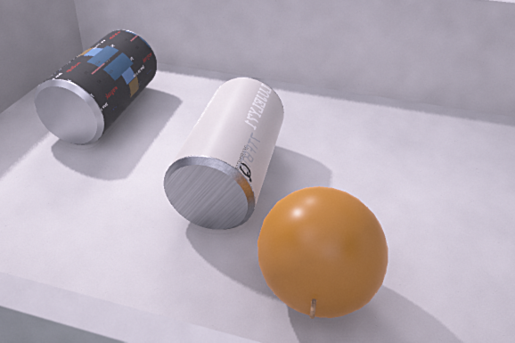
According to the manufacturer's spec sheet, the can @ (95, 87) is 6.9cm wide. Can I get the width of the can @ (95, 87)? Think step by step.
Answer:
Physical size ≈ 6.9 cm (your figure)
No estimate is needed, so the answer is 6.9 cm.
